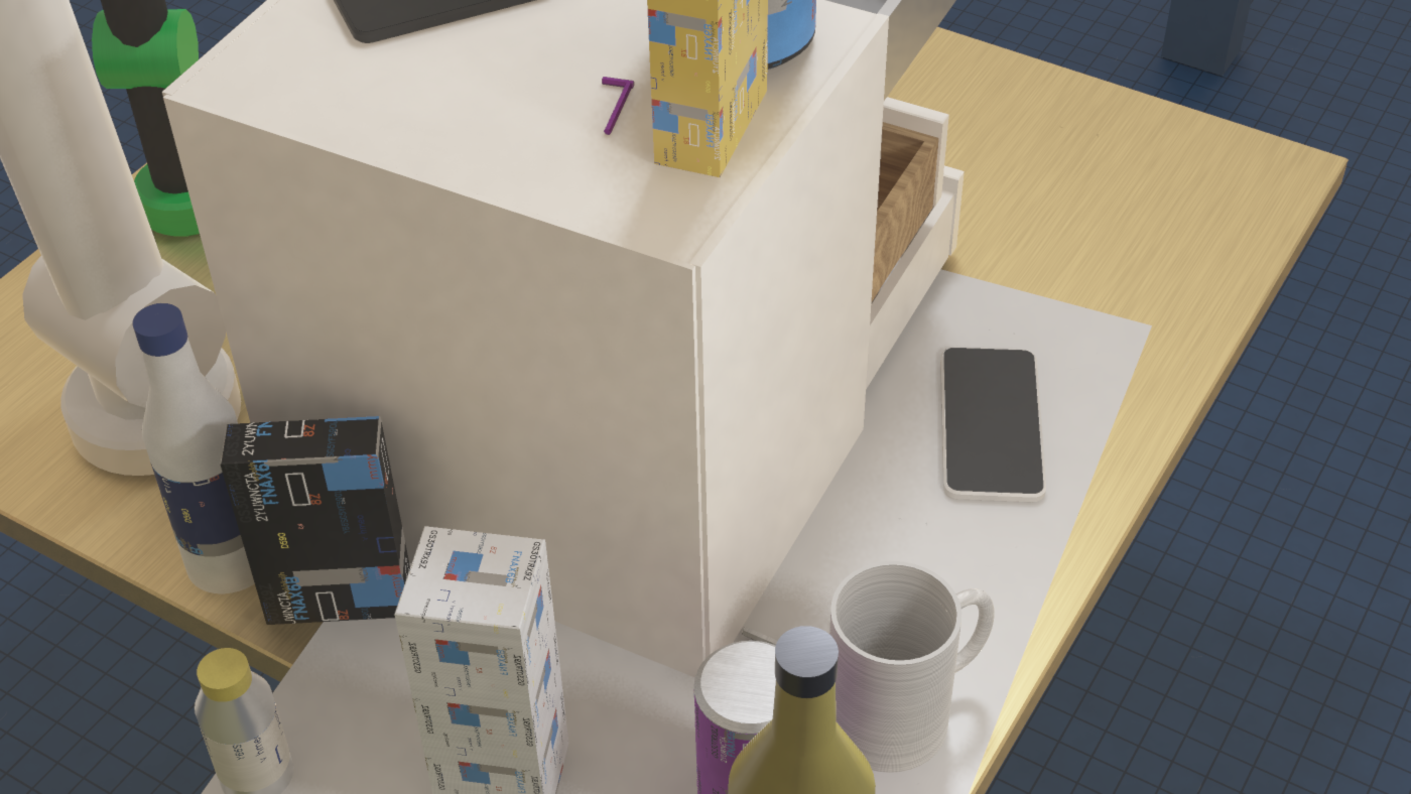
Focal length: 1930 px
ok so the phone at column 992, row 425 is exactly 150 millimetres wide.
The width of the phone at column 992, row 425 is 150 millimetres.
